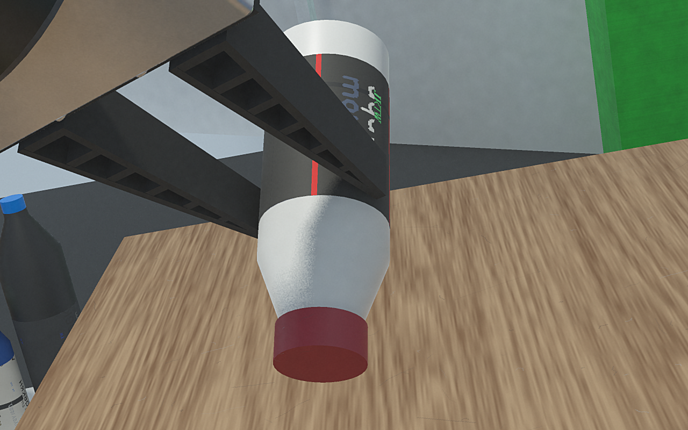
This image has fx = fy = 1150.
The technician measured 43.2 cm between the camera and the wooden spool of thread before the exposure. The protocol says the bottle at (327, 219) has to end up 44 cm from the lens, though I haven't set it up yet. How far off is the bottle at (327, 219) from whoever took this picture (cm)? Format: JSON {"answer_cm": 36.6}
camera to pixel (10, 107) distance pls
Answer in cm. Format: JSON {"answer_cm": 32.4}
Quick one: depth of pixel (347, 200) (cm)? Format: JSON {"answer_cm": 37.1}
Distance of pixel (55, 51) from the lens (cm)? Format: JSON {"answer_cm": 30.1}
